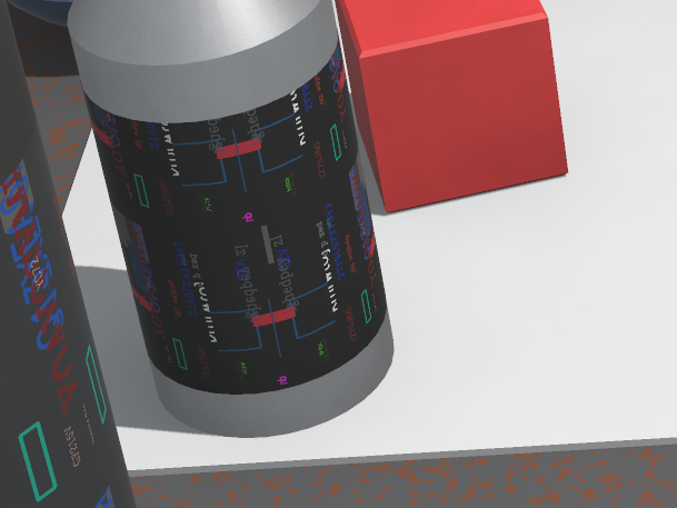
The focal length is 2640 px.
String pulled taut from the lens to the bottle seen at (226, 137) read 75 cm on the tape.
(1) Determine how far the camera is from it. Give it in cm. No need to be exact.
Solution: 75 cm
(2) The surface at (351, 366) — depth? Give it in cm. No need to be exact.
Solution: 81 cm
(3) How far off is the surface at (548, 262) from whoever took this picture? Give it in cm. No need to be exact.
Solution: 86 cm
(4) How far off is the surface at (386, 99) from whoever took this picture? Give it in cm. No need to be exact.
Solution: 88 cm
